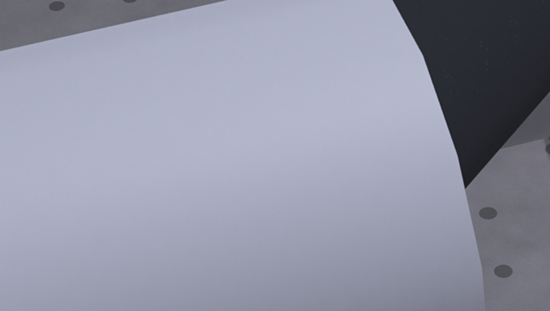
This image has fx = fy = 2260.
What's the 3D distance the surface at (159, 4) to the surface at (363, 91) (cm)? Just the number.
109.4
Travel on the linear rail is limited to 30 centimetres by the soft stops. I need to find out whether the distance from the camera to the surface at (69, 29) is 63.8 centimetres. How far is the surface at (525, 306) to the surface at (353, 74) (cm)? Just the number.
87.4
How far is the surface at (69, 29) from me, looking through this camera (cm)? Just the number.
148.3
